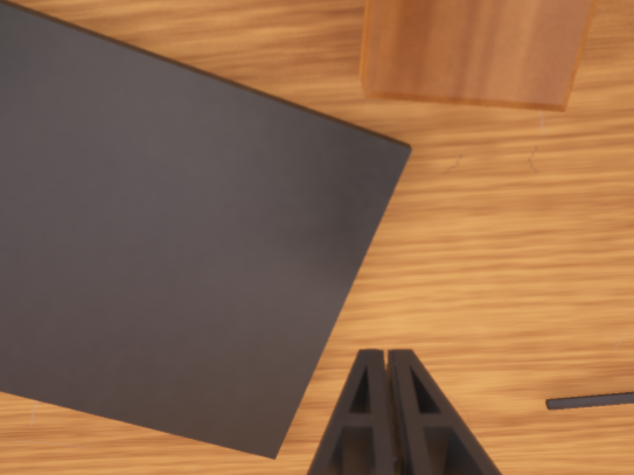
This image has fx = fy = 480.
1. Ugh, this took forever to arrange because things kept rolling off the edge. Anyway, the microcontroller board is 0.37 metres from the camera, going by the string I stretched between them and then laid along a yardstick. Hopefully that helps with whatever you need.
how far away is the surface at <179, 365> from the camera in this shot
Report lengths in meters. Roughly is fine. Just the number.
0.14
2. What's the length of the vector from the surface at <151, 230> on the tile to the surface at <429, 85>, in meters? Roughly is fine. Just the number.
0.07
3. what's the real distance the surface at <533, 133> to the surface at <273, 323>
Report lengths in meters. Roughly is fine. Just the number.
0.08
